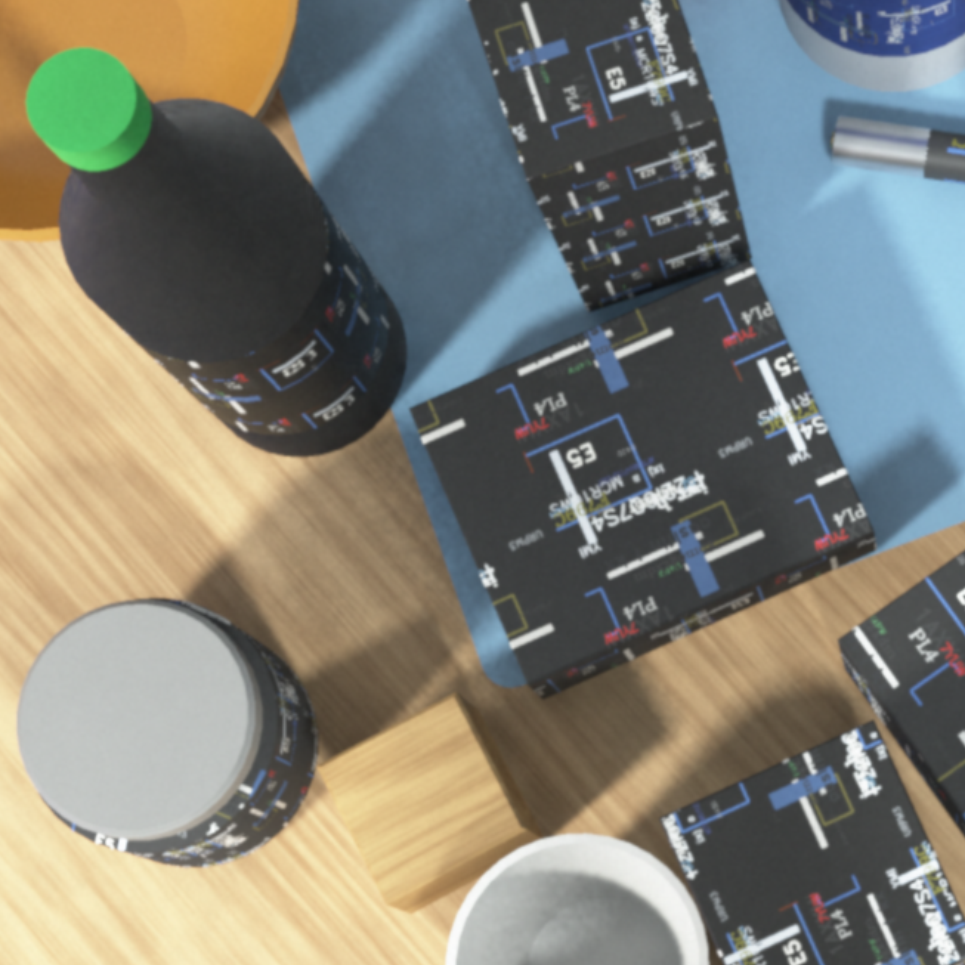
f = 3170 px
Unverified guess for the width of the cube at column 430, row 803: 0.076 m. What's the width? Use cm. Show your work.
Depth: about 107.4 cm
Edge pixels: (354, 843), (505, 765)
Size in pixels = sqrt((505 - 354)^2 + (843 - 765)^2) = 170 px
True size = depth * size in pixels / focal length = 107.4 * 170 / 3170 = 5.8 cm
